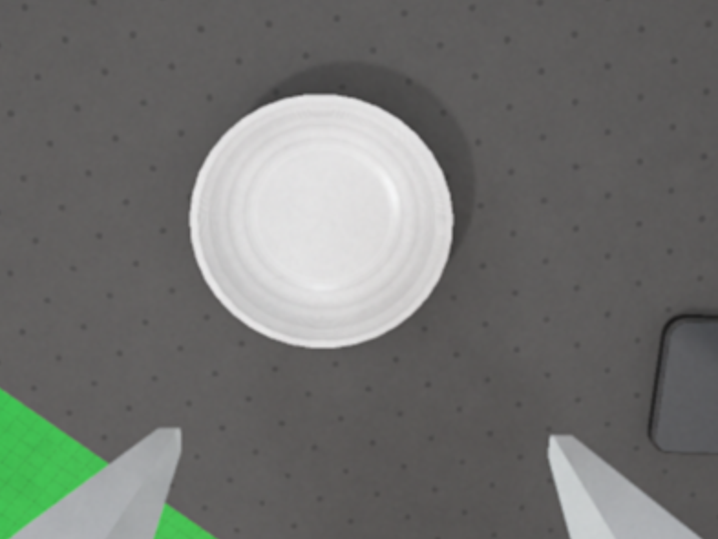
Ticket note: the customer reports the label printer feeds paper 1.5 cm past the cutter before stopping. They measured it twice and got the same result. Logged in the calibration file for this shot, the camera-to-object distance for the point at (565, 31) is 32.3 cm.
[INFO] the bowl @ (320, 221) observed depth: 34.7 cm
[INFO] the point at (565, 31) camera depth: 32.3 cm
